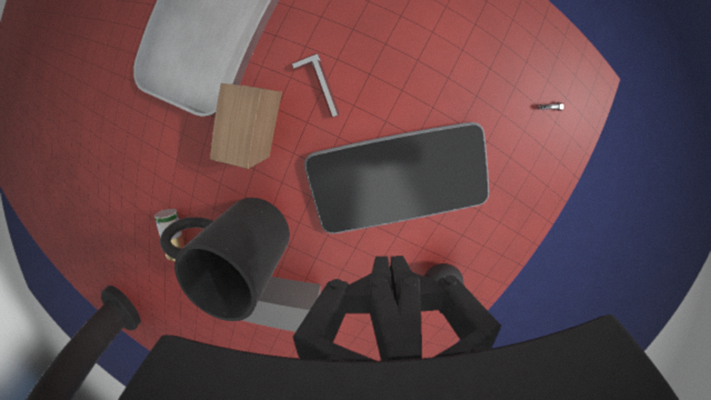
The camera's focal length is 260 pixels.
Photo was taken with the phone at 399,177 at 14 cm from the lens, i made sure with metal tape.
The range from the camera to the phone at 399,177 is 14 cm.
